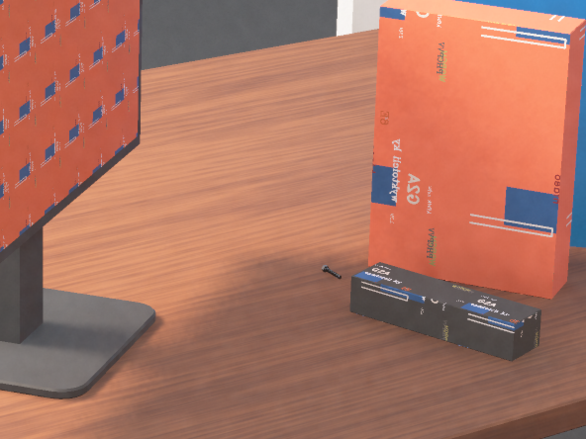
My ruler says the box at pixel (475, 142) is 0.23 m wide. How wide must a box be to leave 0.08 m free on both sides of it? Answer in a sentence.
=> Going by the figure you gave, it's 0.39 m.
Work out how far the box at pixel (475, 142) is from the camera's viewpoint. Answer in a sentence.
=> In camera coordinates, the box at pixel (475, 142) has a depth of 3.11 m.
